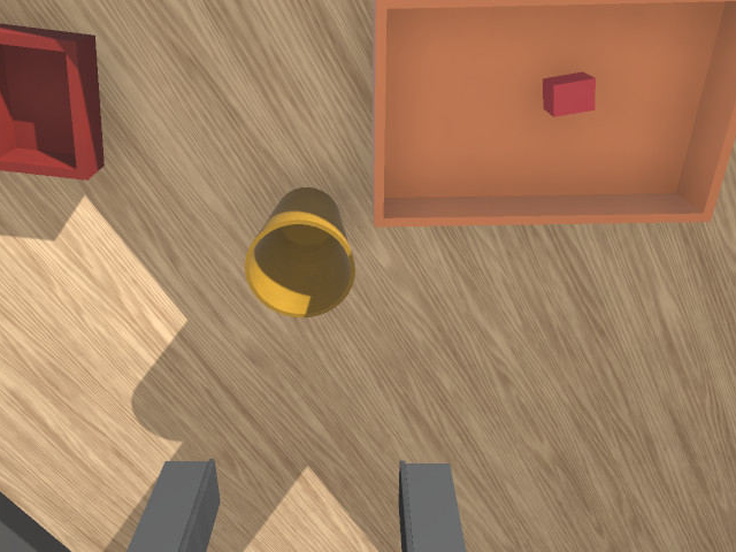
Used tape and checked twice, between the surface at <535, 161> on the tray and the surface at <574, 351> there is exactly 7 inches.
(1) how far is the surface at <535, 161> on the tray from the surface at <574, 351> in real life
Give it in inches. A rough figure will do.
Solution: I'll go with the given 7 inches.
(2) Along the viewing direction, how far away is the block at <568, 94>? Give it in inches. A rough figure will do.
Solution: That's 15 inches.
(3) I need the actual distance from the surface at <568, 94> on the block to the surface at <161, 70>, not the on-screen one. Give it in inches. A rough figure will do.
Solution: 11 inches
